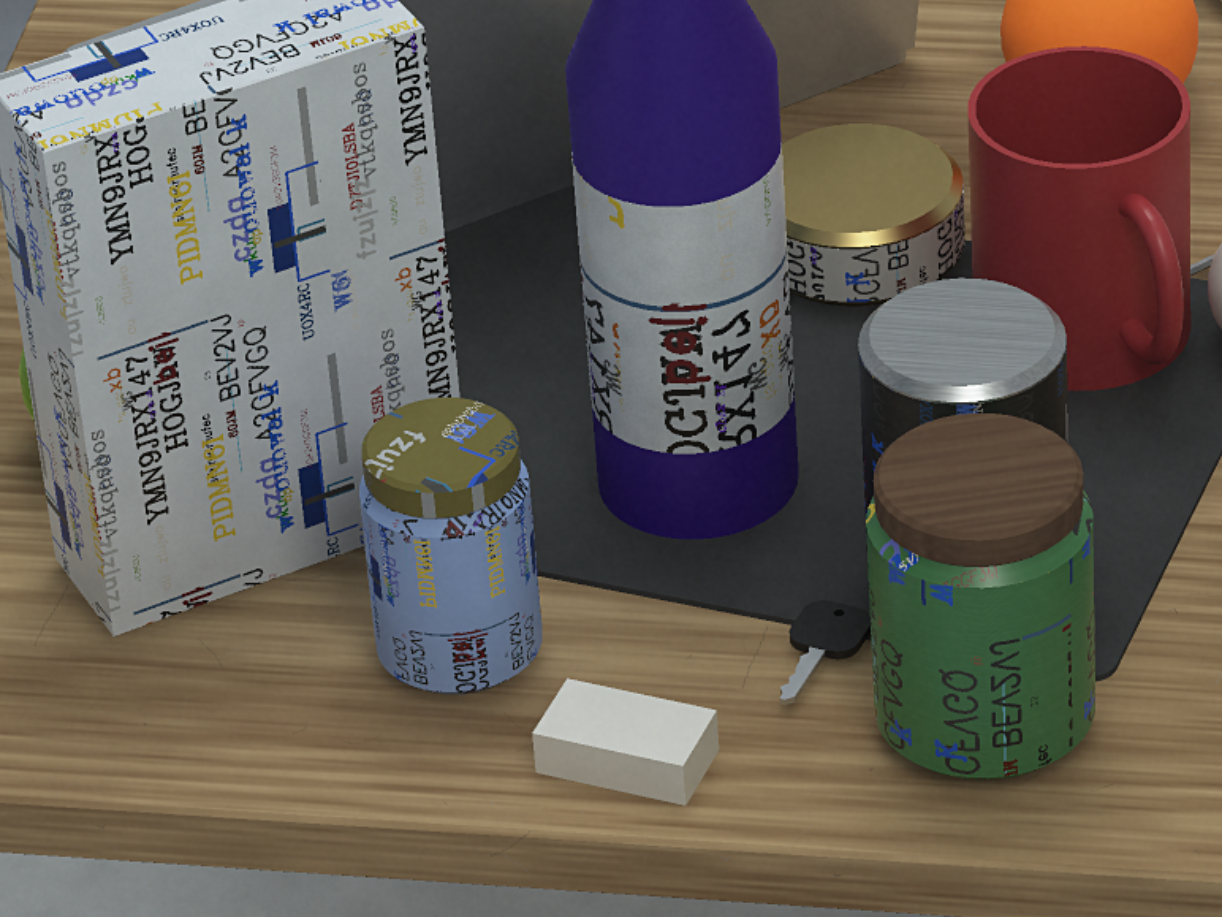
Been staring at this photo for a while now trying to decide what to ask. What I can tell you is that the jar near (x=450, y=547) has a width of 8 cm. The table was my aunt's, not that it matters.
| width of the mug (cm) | 11 |
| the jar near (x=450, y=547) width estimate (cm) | 8 |
